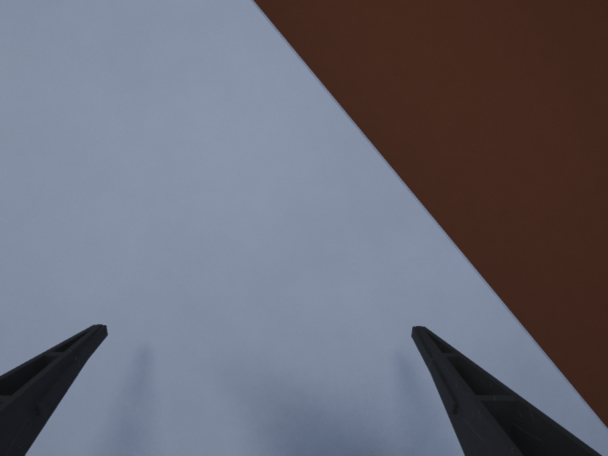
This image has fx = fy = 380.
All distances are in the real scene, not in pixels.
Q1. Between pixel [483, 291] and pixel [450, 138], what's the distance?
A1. Roughly 96.6 cm.

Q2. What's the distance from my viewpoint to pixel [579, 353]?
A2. 103.5 cm.

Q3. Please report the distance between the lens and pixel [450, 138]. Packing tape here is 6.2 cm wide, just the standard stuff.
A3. The camera is 105.2 cm from pixel [450, 138].

